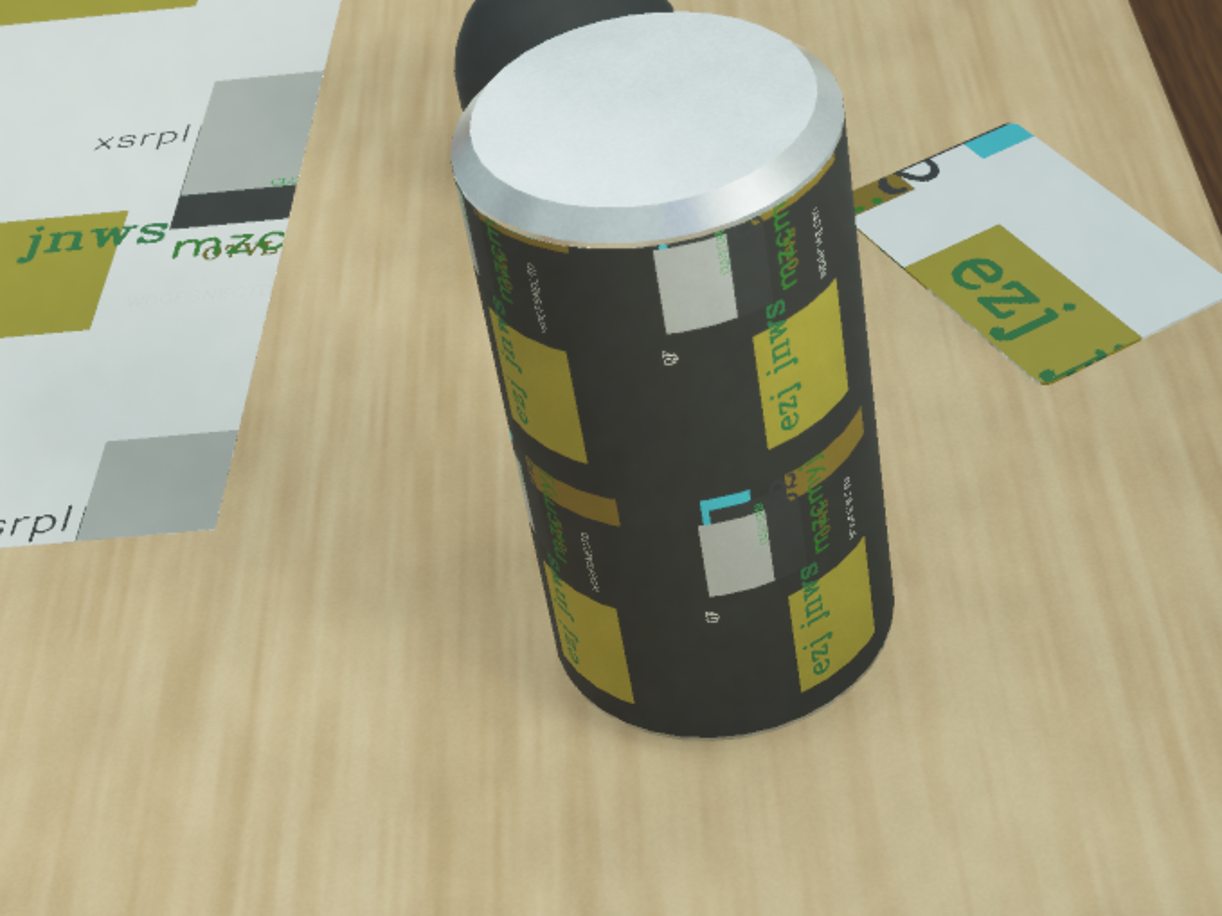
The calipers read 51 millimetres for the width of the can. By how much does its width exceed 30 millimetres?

21 millimetres

